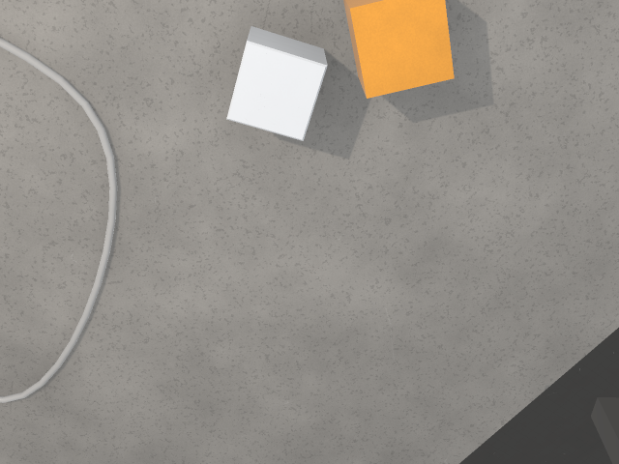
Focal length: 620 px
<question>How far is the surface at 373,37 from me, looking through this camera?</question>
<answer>It's about 11.1 inches away.</answer>
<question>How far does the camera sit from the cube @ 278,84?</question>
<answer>11.5 inches or so.</answer>
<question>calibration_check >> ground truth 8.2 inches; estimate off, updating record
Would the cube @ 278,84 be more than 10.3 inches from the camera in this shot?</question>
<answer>nope</answer>
